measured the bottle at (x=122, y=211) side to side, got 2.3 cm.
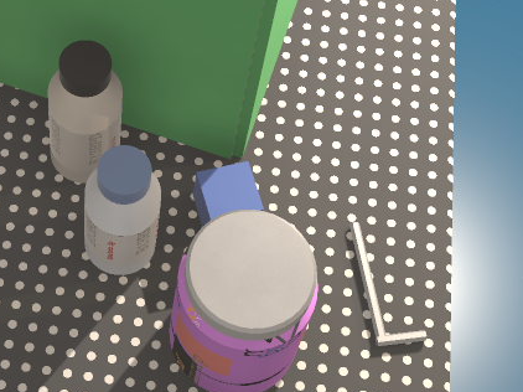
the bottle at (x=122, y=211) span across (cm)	2.3
